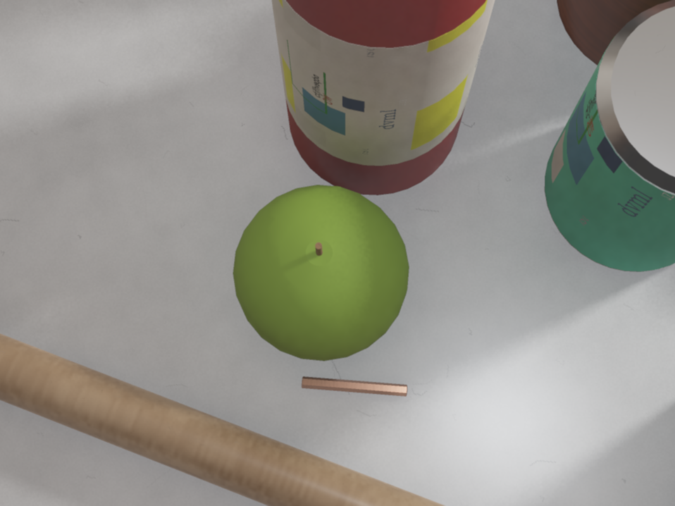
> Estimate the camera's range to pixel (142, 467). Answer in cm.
45.3 cm.
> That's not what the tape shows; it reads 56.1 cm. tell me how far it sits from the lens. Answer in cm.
56.1 cm.
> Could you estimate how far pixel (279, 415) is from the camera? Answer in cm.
56.7 cm.
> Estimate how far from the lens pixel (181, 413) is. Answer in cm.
54 cm.
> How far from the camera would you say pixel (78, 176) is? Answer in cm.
60 cm.
